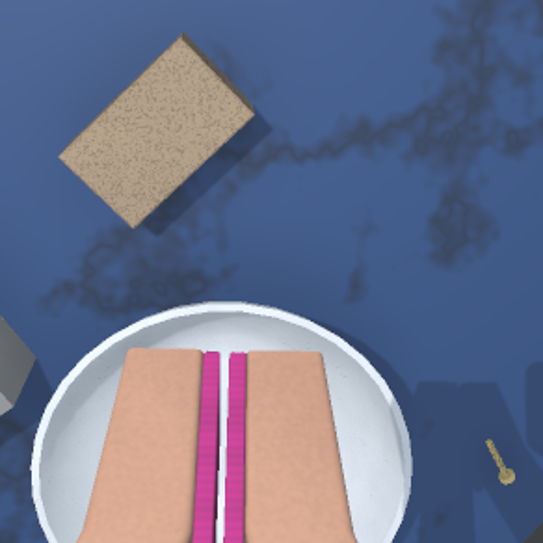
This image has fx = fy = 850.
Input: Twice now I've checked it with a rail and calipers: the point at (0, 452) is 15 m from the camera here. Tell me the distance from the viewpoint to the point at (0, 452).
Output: 15 m can't be right. It looks like about 15.2 inches.
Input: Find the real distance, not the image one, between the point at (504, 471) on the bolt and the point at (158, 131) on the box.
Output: 8.8 inches
